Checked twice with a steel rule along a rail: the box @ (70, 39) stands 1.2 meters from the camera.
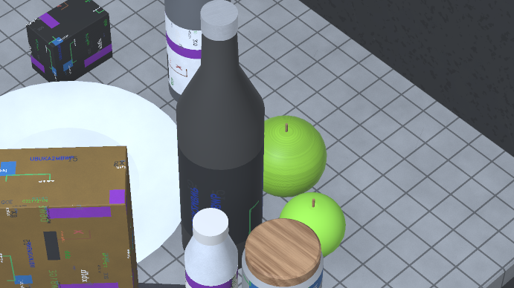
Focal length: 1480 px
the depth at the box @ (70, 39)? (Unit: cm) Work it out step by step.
Depth ≈ 120.0 cm (from the question)
So the depth is 120.0 cm.
